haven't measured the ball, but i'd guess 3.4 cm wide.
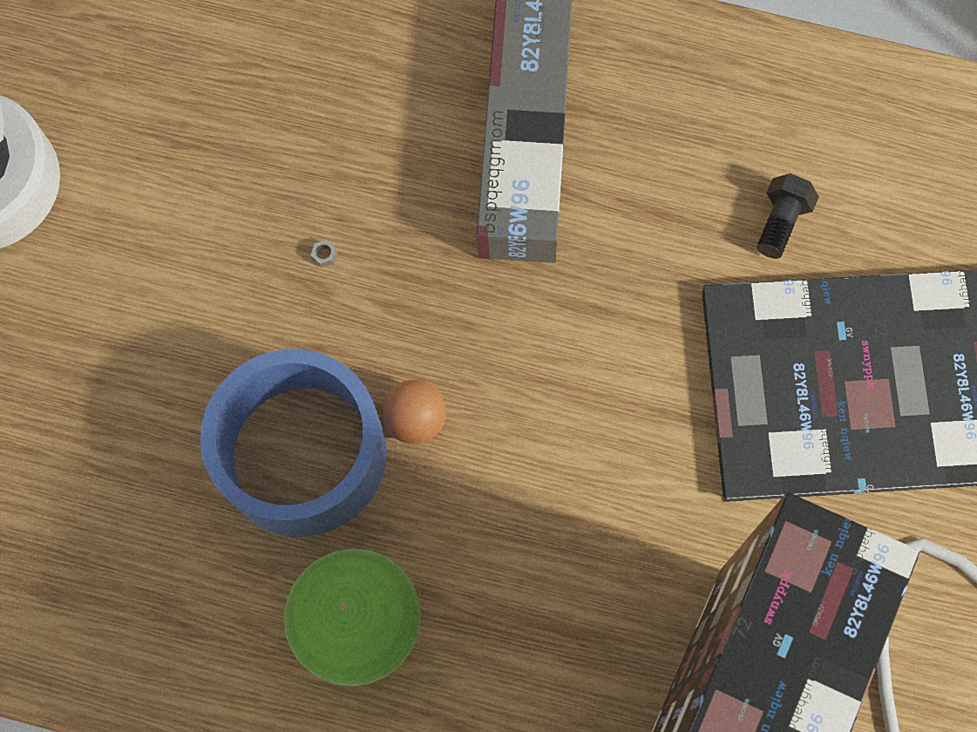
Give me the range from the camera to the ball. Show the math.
True size ~ 3.4 cm
Opposite edges: (381, 411), (445, 411)
Apparent size = 445 - 381 = 64 px
Focal length ~ 1410 px
Depth = focal length * true size / apparent size = 1410 * 3.4 / 64 = 74.9 cm
